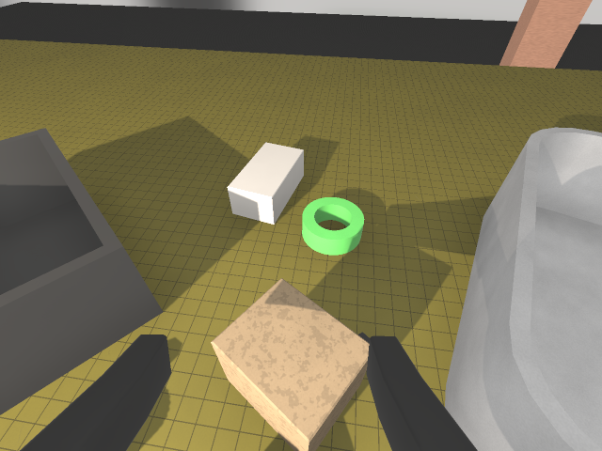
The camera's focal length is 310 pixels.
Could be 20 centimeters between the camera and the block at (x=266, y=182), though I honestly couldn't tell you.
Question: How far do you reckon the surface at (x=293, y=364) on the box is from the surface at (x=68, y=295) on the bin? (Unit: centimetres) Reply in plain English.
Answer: ~12.3 centimeters

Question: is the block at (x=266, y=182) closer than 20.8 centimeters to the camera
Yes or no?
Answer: no

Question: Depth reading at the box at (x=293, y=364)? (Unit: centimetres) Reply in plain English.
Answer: Estimated at 14.2 centimeters.

